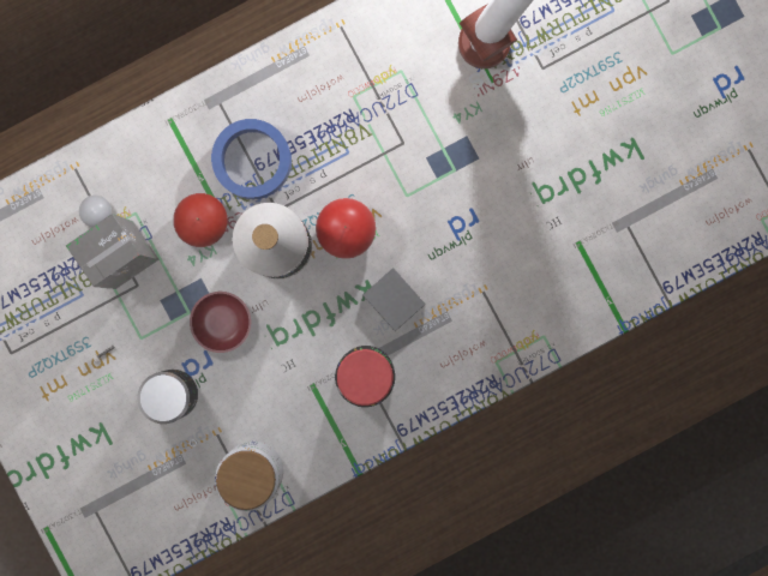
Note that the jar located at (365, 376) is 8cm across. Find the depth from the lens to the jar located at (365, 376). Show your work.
Physical size ≈ 8.0 cm (your figure)
Opposite edges: (335, 376), (394, 376)
Apparent size = 394 - 335 = 59 px
Focal length ≈ 1940 px
Distance from the camera = focal length × physical size / apparent size = 1940 × 8.0 / 59 = 263.1 cm
